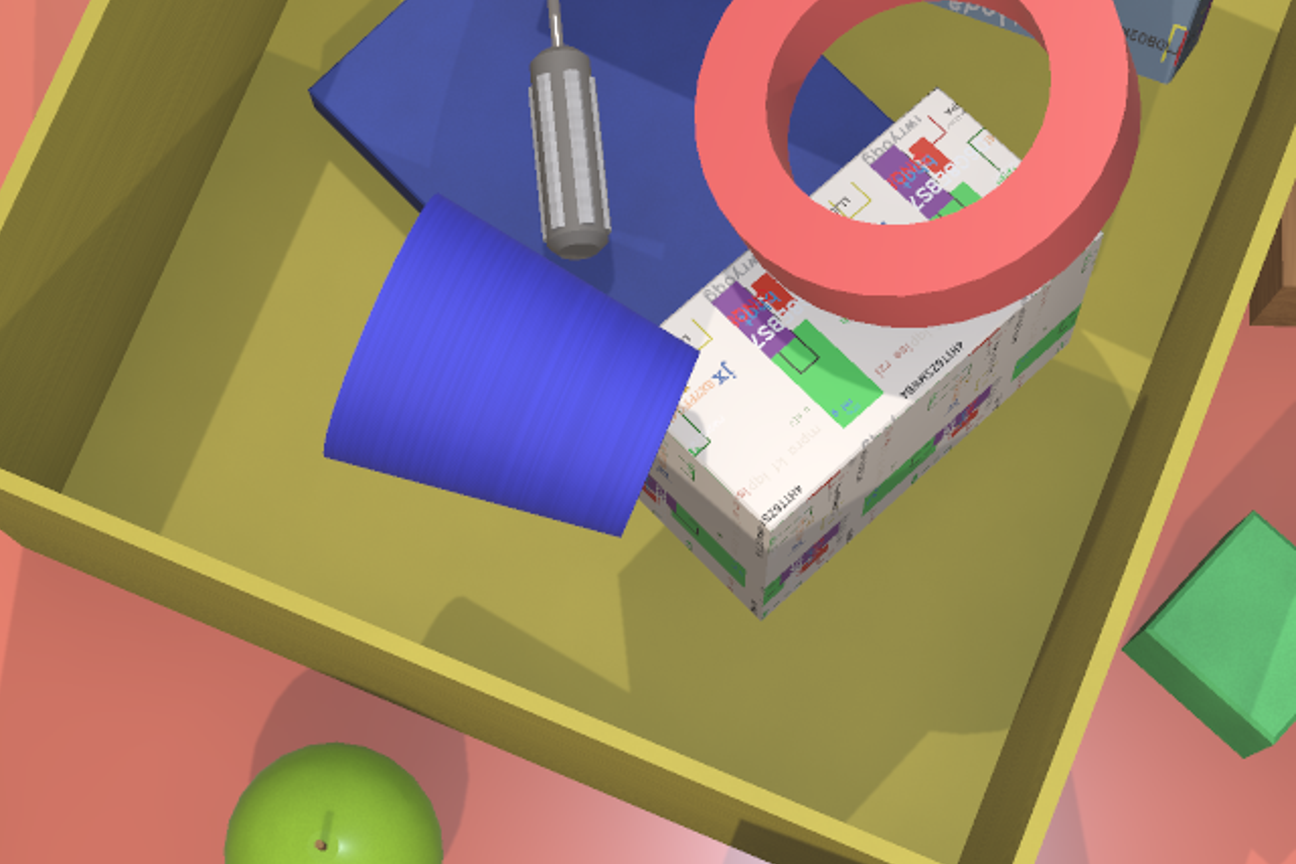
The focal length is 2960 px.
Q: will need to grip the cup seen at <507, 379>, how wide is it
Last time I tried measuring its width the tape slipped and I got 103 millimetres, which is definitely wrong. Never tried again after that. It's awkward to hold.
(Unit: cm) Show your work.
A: Depth ≈ 73.1 cm
Opposite edges: (369, 319), (662, 444)
Apparent size = sqrt((662 - 369)^2 + (444 - 319)^2) = 319 px
Actual size = depth * apparent size / focal length = 73.1 * 319 / 2960 = 7.9 cm
